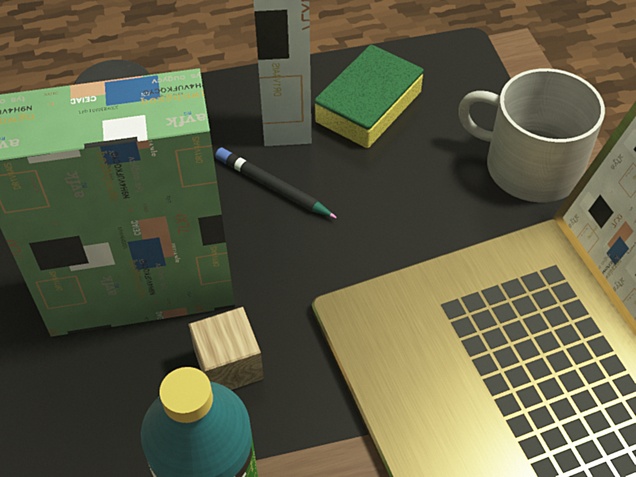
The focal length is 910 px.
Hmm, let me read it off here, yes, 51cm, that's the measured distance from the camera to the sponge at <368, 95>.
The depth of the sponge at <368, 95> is 51cm.
